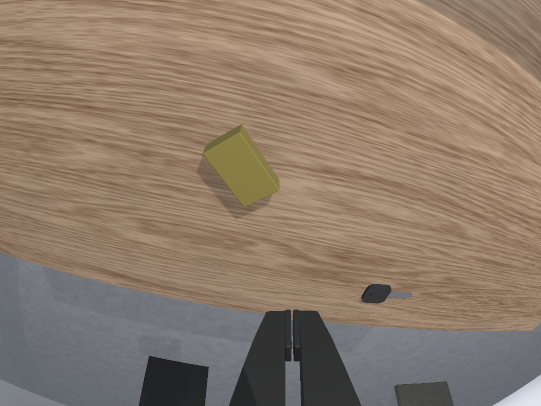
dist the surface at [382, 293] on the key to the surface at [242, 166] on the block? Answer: ~18 cm
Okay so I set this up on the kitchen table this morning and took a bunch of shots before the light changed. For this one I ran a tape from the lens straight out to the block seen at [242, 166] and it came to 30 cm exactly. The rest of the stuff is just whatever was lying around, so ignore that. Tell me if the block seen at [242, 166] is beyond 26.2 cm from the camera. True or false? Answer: True
